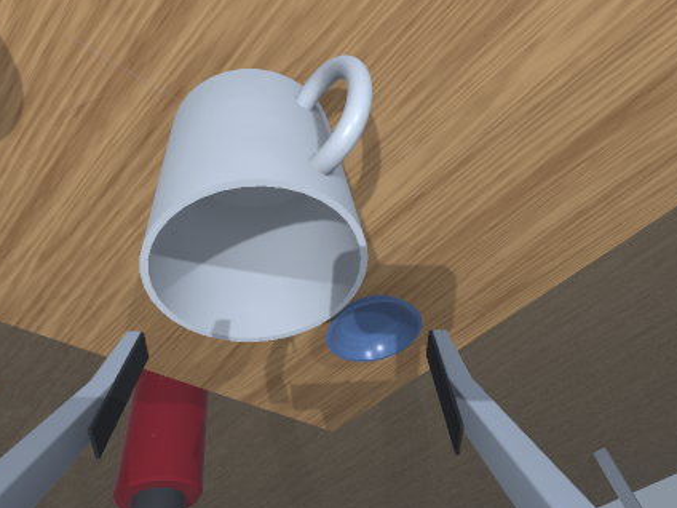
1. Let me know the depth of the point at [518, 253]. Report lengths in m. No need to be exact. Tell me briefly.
The scene depth at the point at [518, 253] is 0.36m.
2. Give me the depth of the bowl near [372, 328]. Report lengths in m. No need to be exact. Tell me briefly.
The bowl near [372, 328] is at a depth of 0.39m.
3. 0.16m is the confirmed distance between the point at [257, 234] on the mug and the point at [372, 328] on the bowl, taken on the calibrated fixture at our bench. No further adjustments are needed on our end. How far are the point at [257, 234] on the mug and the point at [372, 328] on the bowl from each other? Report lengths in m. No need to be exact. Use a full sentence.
Measured point to point, the point at [257, 234] on the mug and the point at [372, 328] on the bowl are 0.16m apart.
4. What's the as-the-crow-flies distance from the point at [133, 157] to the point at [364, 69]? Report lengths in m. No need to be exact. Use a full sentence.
The distance from the point at [133, 157] to the point at [364, 69] is 0.15m.
